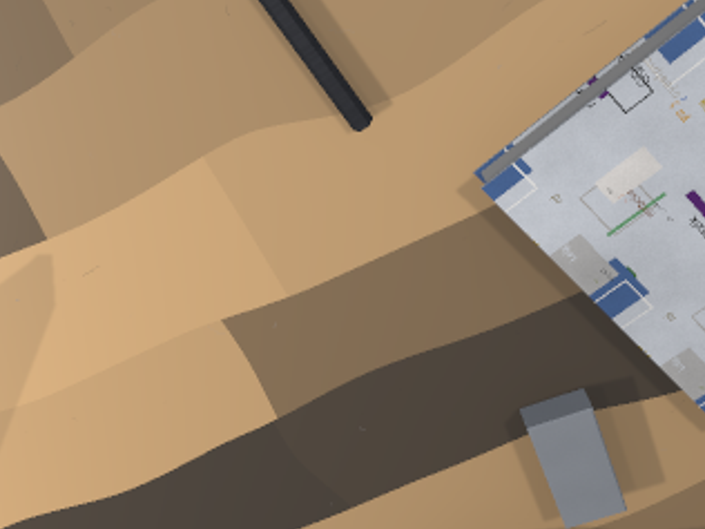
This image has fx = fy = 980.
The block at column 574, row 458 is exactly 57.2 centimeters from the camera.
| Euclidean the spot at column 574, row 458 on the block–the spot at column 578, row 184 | 17.5 centimeters. |
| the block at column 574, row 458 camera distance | 57.2 centimeters. |
